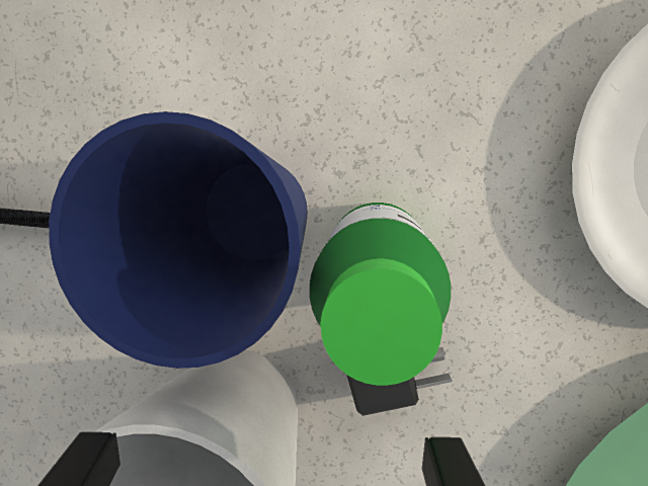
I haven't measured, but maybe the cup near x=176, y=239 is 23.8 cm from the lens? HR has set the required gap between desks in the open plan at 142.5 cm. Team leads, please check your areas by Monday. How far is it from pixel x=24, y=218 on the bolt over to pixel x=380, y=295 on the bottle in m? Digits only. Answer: 0.199
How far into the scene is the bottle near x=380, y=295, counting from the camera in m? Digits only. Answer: 0.122
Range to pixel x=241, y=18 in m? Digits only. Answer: 0.225
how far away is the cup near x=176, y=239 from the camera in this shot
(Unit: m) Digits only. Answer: 0.208
